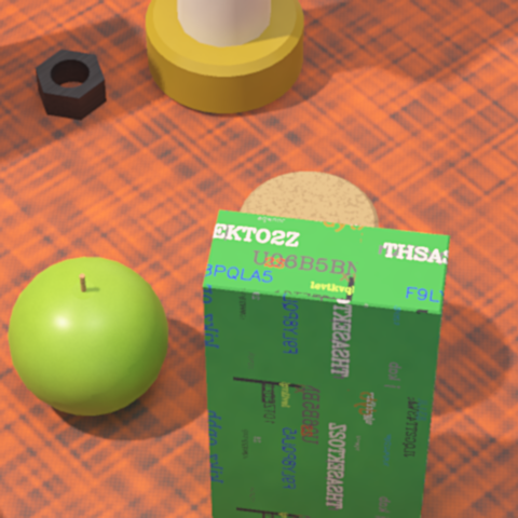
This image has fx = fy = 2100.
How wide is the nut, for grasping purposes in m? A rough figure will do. 0.03 m
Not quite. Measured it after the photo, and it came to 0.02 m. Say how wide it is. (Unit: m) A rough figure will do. 0.02 m
